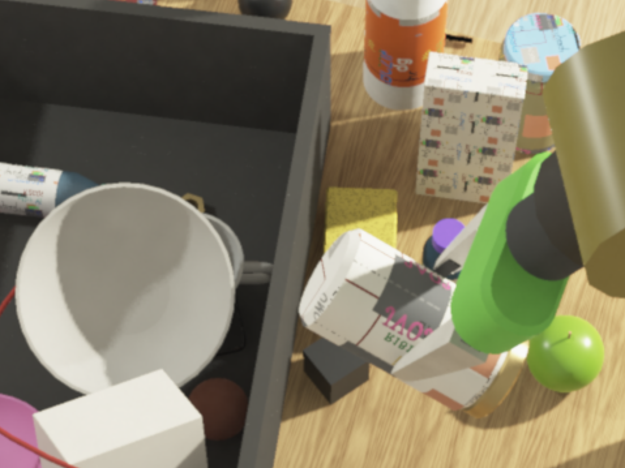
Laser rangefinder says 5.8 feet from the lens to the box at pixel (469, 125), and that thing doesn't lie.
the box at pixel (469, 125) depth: 5.8 feet
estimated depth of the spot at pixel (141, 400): 5.3 feet
